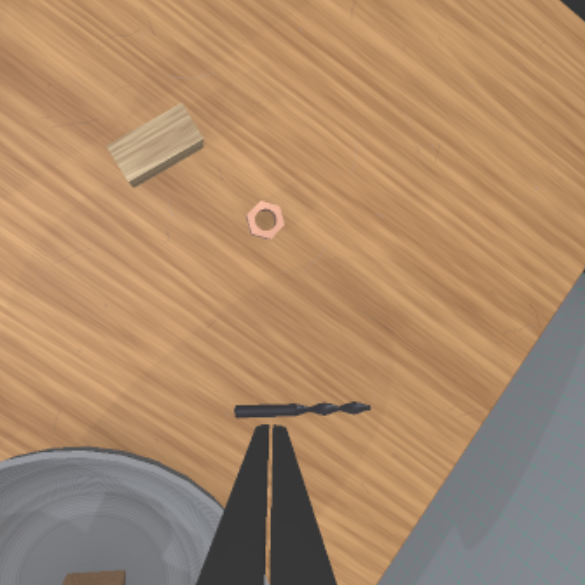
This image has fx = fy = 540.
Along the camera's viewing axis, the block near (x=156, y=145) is 28.3 cm out.
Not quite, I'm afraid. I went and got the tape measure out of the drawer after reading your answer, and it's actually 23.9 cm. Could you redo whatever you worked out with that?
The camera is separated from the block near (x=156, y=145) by 23.9 cm.
